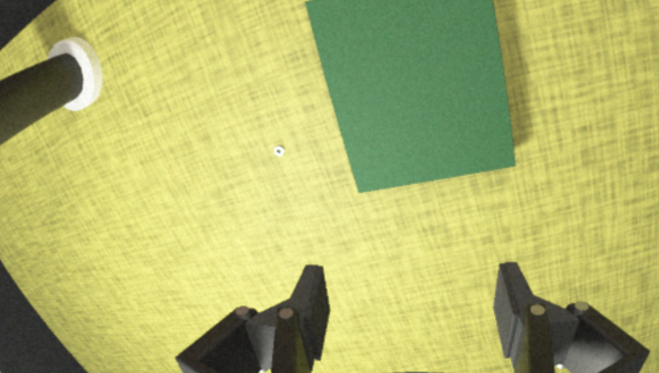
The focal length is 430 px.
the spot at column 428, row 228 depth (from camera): 47.8 centimetres.
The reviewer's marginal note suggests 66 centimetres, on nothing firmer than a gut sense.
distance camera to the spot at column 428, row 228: 47.8 centimetres.
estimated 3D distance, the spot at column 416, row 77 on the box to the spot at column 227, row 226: 30.8 centimetres.
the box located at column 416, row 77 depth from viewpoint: 36.2 centimetres.
